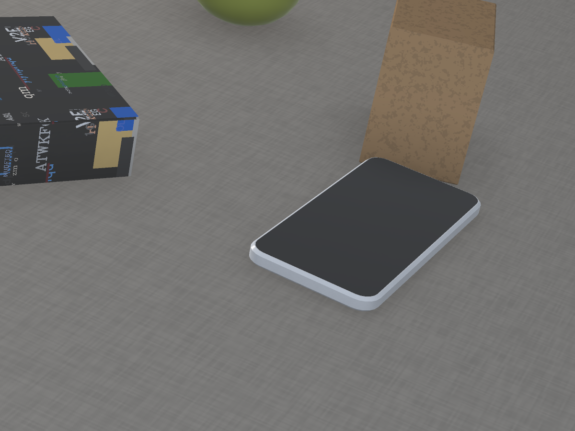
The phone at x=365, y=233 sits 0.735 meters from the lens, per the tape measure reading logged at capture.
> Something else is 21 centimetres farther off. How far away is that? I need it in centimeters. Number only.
94.5
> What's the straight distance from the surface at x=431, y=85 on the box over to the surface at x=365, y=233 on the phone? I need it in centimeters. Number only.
10.8
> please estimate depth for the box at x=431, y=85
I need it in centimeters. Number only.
79.5
